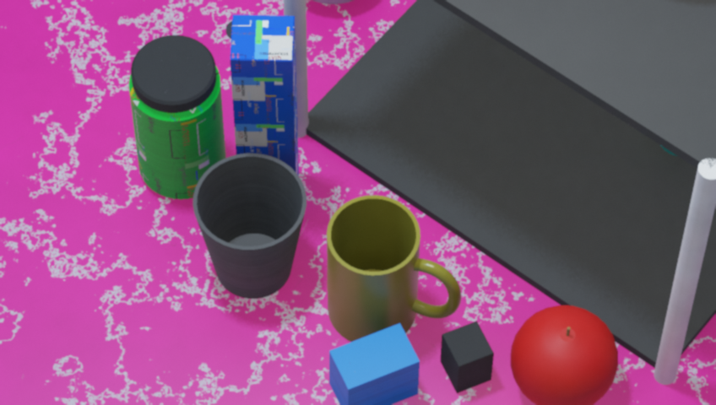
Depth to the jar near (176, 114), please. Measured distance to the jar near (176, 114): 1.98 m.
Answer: 1.98 m
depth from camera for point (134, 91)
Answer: 1.99 m
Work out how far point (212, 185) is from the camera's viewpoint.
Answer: 1.99 m
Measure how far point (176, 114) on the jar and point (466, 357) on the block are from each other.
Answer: 0.29 m
